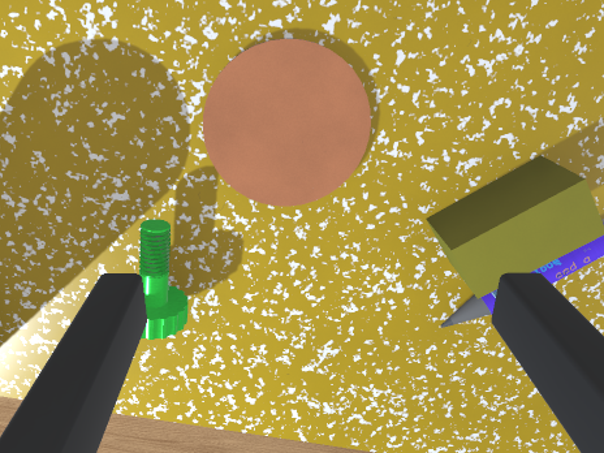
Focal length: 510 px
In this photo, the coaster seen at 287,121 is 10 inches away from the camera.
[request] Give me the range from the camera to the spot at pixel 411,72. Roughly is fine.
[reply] The scene depth at the spot at pixel 411,72 is 10 inches.
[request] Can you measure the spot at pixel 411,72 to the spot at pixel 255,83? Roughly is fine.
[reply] The spot at pixel 411,72 and the spot at pixel 255,83 are 3 inches apart.
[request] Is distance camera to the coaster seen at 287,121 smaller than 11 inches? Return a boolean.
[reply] True
